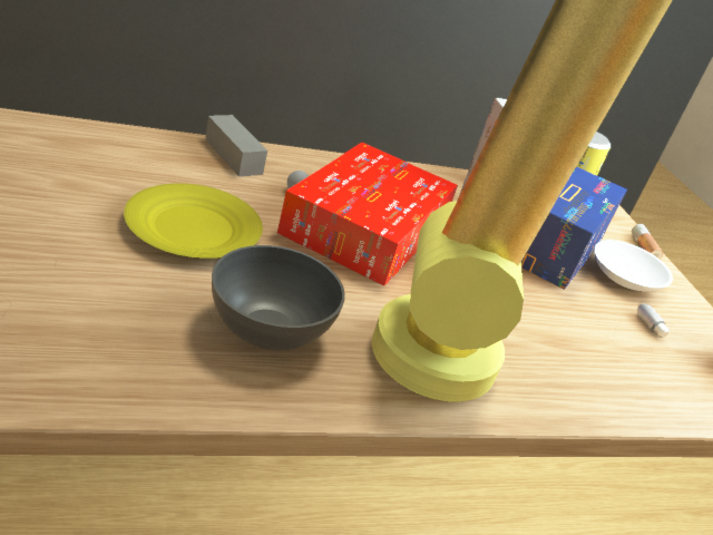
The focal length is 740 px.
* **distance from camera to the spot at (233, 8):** 1138 mm
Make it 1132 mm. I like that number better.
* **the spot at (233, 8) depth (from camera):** 1138 mm
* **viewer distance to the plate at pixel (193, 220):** 855 mm
